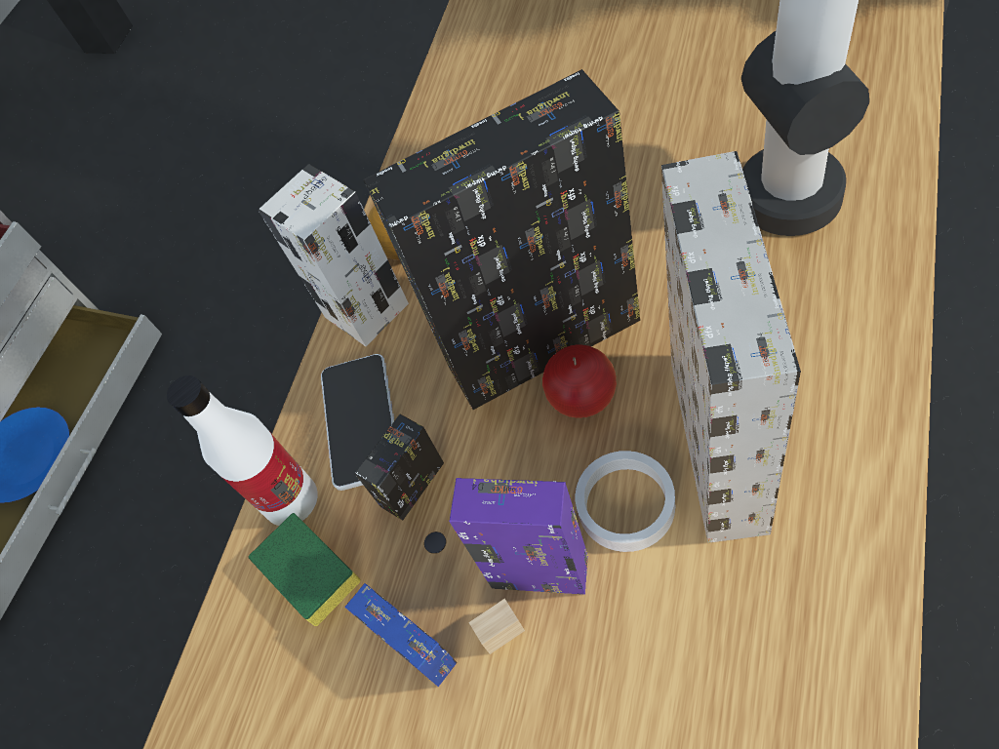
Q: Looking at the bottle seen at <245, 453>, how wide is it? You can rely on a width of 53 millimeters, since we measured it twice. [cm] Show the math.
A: Physical size = 5.3 cm, as given
So the width is 5.3 cm.
